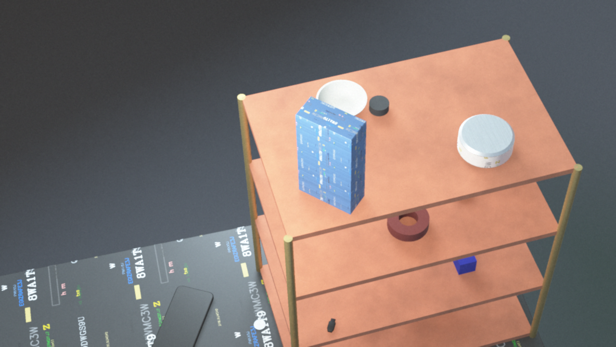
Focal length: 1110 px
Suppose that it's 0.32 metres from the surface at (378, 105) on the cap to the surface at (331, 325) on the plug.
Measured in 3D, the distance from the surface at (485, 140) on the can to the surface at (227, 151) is 1.46 metres.
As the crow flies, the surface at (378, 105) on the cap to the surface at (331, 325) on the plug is 0.32 metres.
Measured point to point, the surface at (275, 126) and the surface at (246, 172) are 0.17 metres apart.
